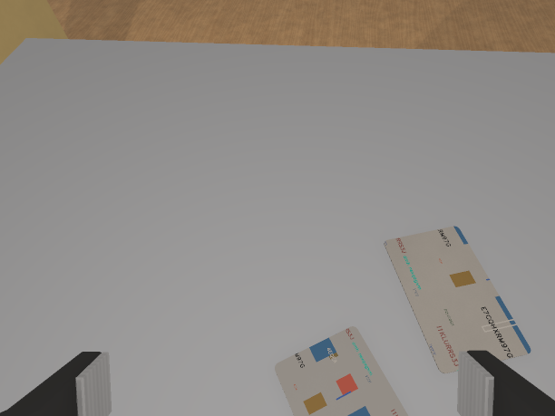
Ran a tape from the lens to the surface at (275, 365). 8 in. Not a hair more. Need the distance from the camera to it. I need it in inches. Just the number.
8

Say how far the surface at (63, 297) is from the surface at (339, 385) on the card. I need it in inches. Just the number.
7

